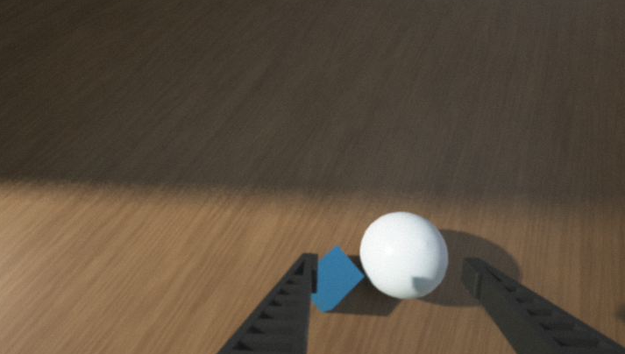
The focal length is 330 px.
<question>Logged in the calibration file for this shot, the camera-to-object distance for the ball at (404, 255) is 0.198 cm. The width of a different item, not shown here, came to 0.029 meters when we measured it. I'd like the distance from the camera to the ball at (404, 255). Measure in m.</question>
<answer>0.198 cm can't be right. It looks like about 0.198 meters.</answer>
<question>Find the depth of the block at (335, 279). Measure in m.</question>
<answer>0.21 meters</answer>
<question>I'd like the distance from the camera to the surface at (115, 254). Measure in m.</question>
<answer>0.214 meters</answer>
